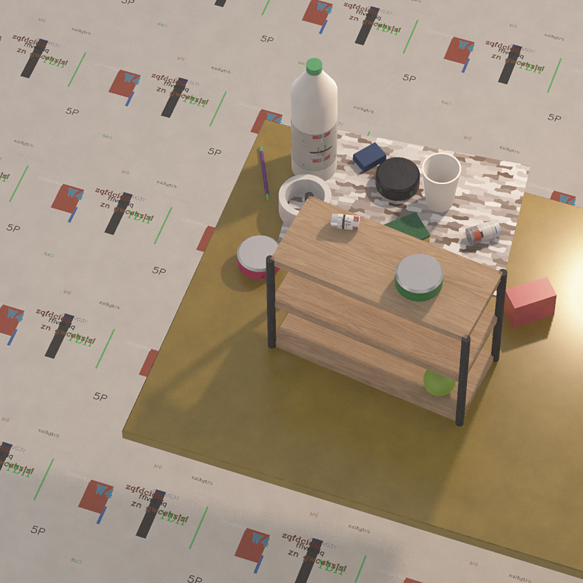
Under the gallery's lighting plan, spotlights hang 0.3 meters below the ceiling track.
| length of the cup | 0.1 meters |
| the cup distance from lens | 5.6 meters |
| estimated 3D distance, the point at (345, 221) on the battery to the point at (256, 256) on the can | 0.3 meters |
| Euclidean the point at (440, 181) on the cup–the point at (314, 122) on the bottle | 0.3 meters |
